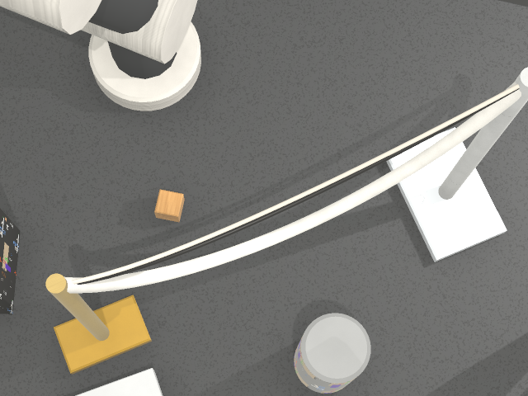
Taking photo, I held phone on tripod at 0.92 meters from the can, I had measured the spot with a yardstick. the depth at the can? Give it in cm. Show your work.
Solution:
Distance = 92.0 cm (given)
So the depth is 92.0 cm.
